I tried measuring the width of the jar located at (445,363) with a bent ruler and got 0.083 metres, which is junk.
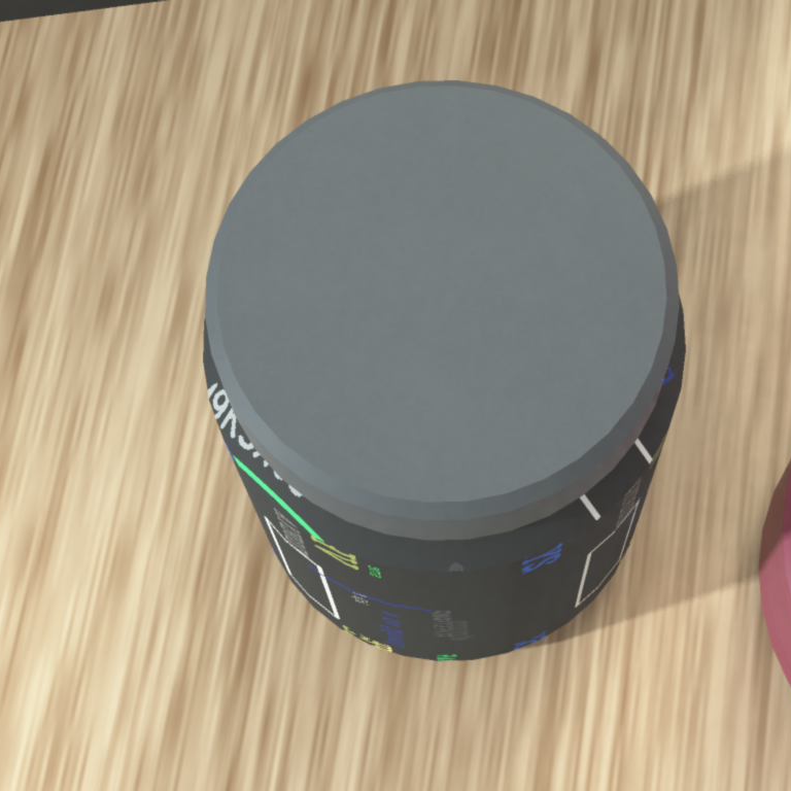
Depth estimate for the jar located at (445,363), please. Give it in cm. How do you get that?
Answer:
True size ≈ 7.2 cm
Opposite edges: (205, 370), (683, 370)
Size in pixels = 683 - 205 = 478 px
Focal length ≈ 1780 px
Depth = focal length * true size / size in pixels = 1780 * 7.2 / 478 = 26.8 cm
